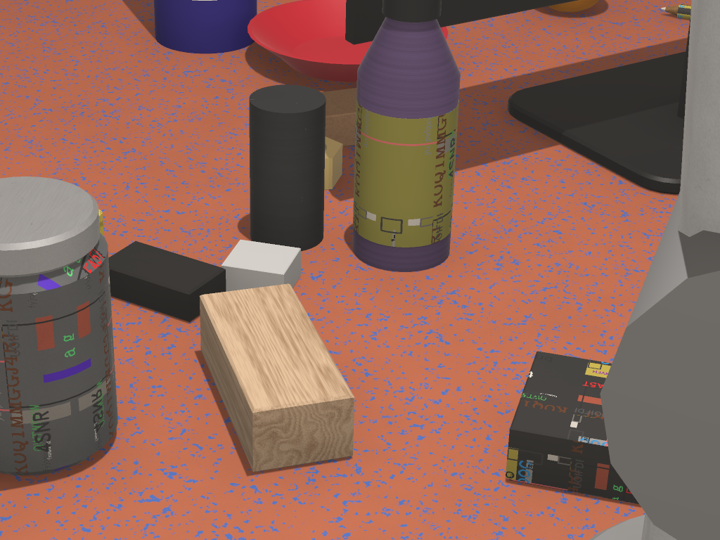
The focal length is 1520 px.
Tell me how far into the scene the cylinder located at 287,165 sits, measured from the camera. The depth of the cylinder located at 287,165 is 808 mm.
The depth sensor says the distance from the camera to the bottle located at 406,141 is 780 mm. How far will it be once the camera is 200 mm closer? It works out to 580 mm.
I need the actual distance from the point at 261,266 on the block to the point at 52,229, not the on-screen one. A straight line from the point at 261,266 on the block to the point at 52,229 would be 192 mm long.
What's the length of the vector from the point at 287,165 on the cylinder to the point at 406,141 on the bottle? The segment joining the point at 287,165 on the cylinder and the point at 406,141 on the bottle has a length of 69 mm.
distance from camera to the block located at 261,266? The distance from the camera to the block located at 261,266 is 782 mm.
